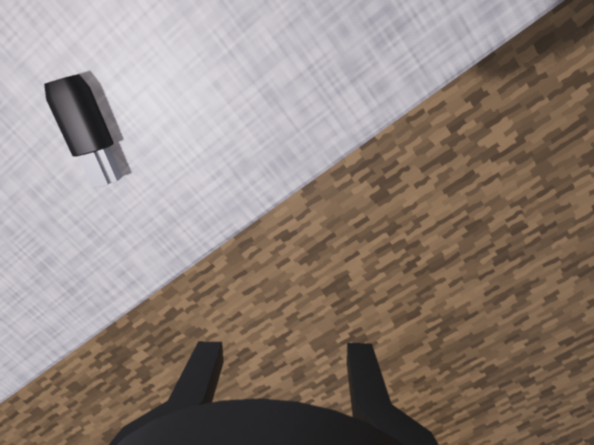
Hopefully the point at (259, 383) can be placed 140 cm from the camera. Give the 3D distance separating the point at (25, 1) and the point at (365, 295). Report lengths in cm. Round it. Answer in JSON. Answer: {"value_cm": 94}
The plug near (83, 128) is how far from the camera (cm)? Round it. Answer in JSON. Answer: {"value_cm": 19}
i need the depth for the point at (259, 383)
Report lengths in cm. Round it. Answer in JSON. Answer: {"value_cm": 116}
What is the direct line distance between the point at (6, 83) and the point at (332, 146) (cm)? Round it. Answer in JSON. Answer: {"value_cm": 14}
